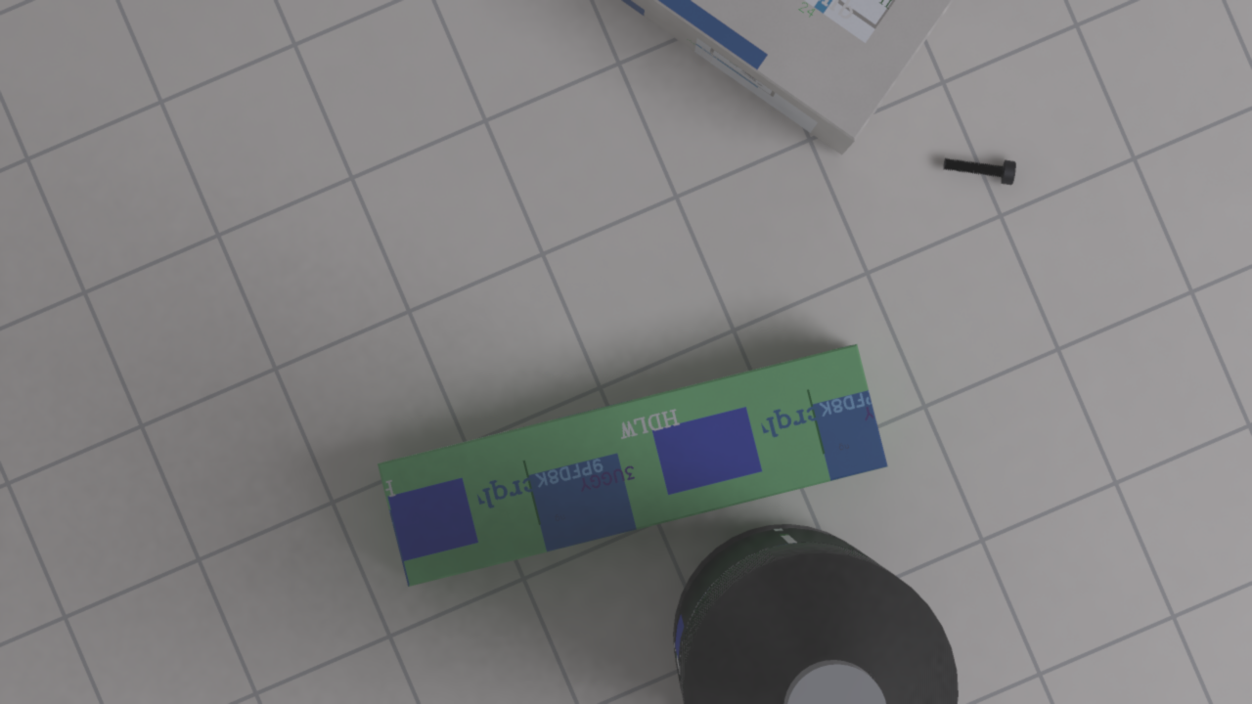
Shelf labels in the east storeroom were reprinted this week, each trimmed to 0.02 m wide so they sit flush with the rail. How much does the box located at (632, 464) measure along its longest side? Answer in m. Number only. 0.19
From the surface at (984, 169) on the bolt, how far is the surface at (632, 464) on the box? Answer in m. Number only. 0.18
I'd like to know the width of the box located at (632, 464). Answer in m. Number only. 0.05
